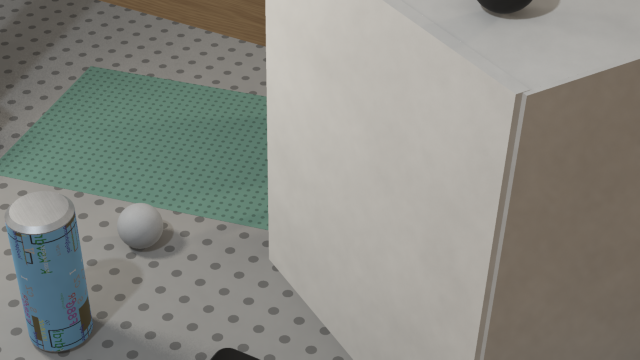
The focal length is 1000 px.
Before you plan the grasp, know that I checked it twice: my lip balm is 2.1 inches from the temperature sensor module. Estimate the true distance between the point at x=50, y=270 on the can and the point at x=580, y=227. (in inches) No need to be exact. 16 inches
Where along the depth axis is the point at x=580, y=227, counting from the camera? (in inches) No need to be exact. 25 inches
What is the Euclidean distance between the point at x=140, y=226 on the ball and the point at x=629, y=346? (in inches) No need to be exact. 17 inches
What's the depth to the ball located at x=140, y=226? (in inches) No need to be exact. 36 inches
